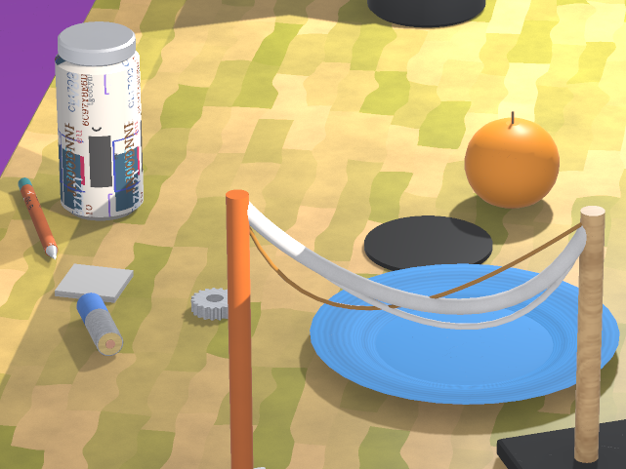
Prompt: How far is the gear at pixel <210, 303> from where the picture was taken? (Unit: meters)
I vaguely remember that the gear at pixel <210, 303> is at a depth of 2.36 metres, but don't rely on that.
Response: The gear at pixel <210, 303> sits about 2.98 metres away.

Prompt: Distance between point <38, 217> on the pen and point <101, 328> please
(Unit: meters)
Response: Estimated: 0.23 metres.

